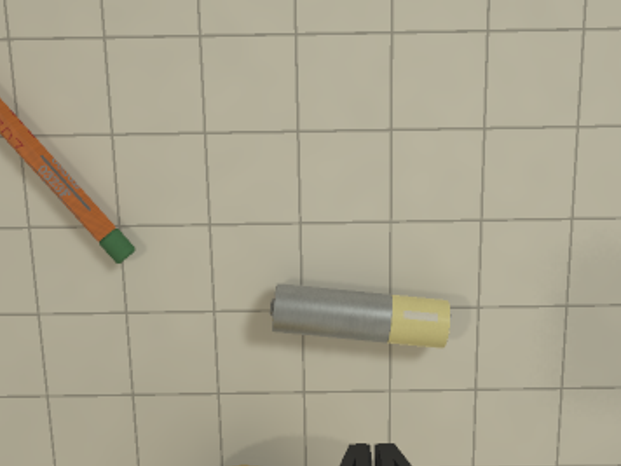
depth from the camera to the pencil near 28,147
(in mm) 265 mm
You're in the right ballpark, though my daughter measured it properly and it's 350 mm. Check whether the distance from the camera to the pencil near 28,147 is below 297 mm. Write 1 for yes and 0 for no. 0
